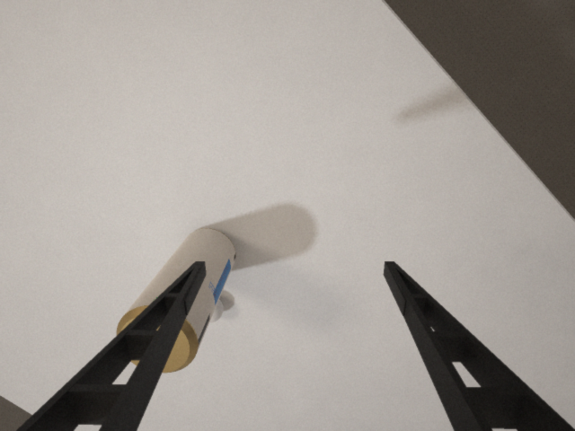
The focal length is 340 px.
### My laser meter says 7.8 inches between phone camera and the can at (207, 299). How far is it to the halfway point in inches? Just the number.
3.9

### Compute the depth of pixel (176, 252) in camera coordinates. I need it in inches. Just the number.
9.1

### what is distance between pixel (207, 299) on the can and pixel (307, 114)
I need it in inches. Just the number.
5.4

